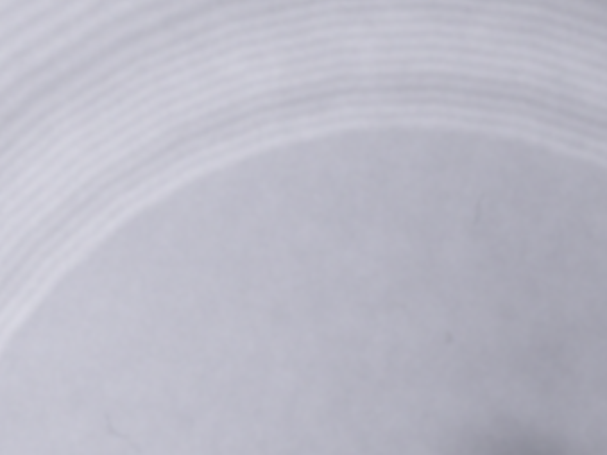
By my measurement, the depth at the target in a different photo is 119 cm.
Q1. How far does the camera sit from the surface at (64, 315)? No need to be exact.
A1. about 17 cm

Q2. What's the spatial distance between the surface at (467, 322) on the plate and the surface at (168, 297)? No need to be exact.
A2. about 4 cm

